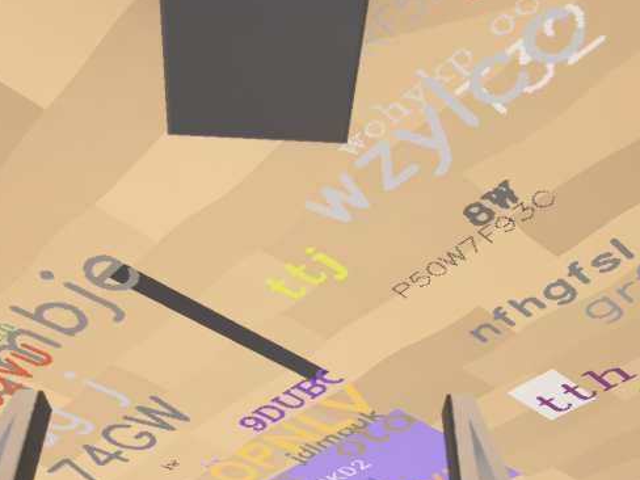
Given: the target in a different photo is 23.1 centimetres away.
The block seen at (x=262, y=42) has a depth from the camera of 18 centimetres.
